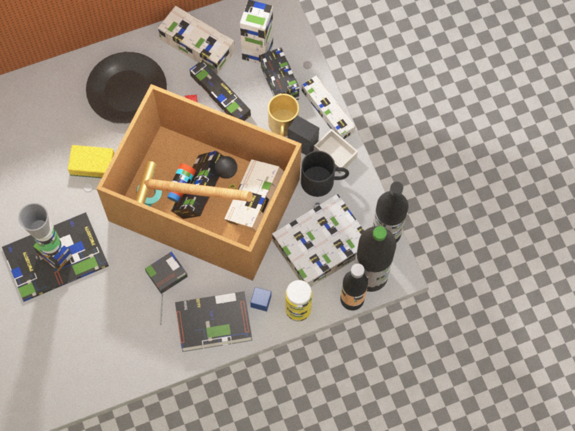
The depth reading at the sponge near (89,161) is 3.18 m.
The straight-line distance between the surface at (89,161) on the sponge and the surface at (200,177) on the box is 0.3 m.
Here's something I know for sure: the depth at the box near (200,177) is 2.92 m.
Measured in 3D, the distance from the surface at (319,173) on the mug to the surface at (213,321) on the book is 0.45 m.
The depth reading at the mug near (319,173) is 3.02 m.
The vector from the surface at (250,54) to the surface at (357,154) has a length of 0.37 m.
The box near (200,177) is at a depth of 2.92 m.
